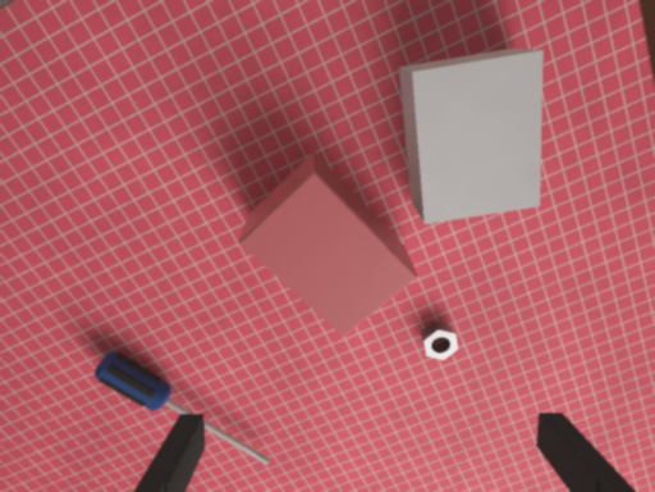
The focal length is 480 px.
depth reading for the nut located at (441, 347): 0.301 m
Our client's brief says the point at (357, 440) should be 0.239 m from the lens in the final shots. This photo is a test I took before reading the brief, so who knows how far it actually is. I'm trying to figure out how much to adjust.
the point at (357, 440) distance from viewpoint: 0.336 m
